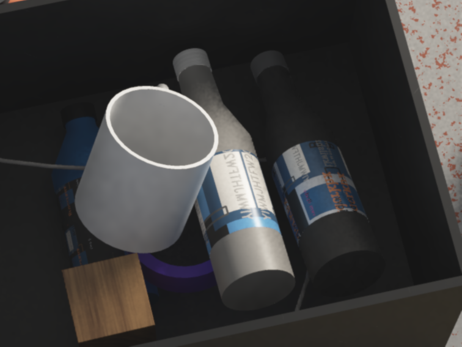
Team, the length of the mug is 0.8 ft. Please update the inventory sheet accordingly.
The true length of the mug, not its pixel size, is 0.8 ft.
